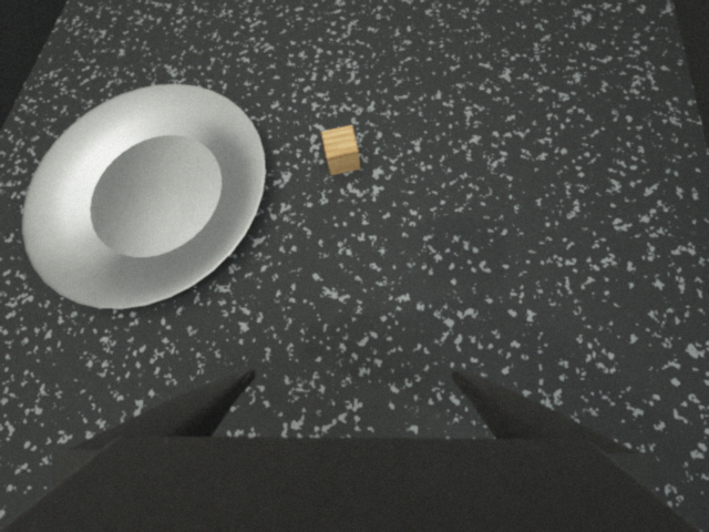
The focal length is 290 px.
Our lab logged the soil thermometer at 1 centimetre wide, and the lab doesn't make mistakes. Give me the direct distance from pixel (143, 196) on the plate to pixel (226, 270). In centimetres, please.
12.5
